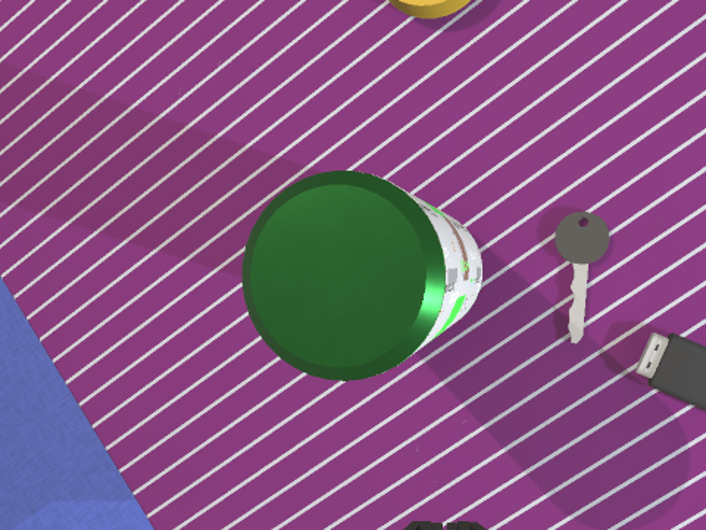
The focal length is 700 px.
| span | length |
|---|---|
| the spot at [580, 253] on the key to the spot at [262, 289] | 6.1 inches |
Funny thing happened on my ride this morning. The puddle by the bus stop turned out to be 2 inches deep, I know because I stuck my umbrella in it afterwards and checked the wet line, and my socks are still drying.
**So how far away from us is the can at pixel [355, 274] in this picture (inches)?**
6.7 inches

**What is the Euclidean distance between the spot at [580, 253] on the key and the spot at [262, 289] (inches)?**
6.1 inches

